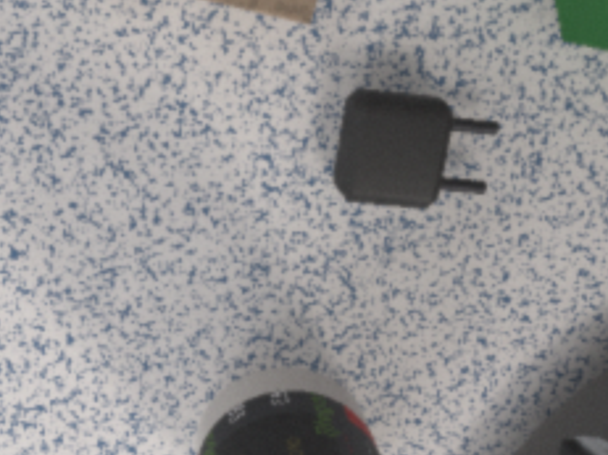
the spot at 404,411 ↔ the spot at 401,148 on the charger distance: 10.3 cm.
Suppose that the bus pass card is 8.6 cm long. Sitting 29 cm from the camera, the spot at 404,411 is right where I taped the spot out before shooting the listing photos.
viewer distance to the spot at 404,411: 29 cm.
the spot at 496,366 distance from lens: 28.9 cm.
